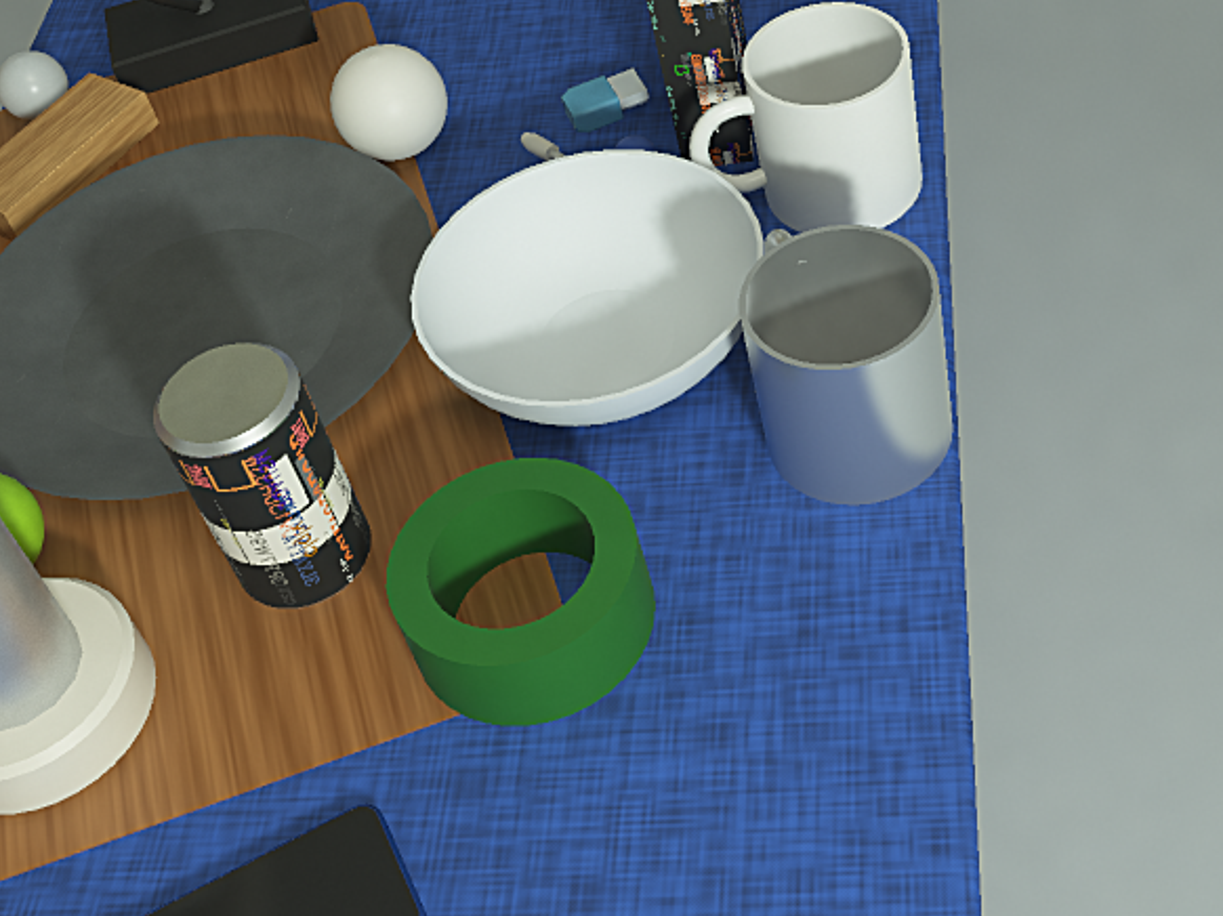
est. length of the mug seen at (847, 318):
13 cm
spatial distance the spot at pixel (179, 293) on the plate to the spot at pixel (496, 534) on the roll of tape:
29 cm
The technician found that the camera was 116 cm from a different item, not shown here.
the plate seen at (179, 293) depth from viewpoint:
107 cm
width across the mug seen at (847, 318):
9 cm
